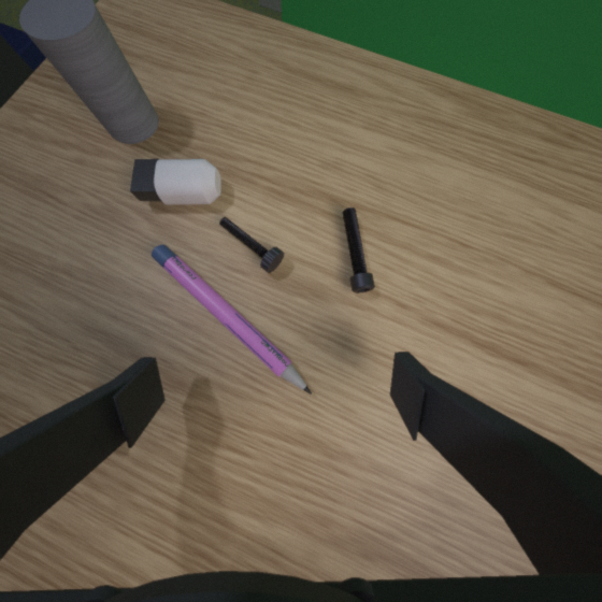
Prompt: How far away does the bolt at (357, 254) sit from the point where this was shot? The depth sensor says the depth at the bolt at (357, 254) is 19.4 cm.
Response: 19.4 cm from the camera.

